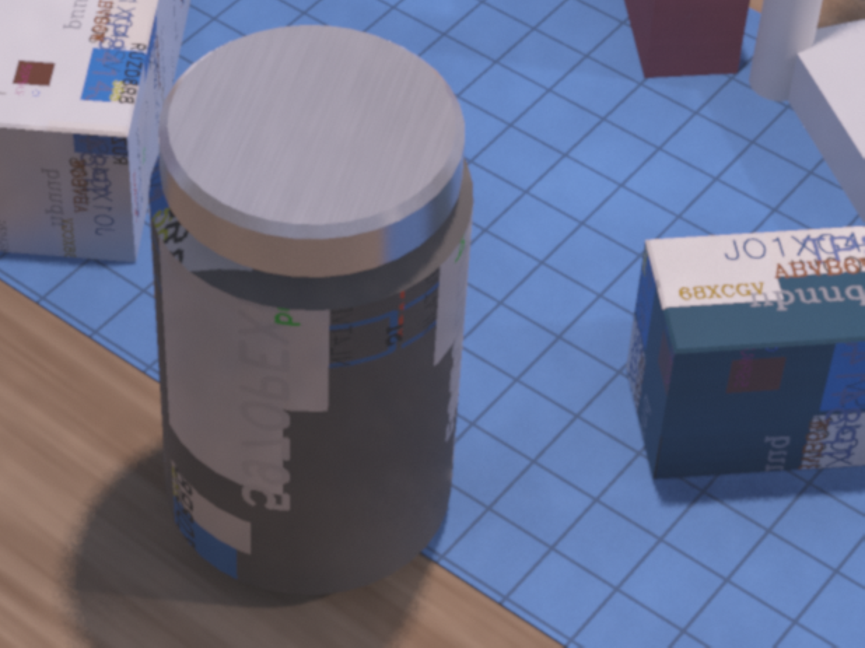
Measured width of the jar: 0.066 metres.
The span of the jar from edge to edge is 0.066 metres.
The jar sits 0.491 metres from the camera.
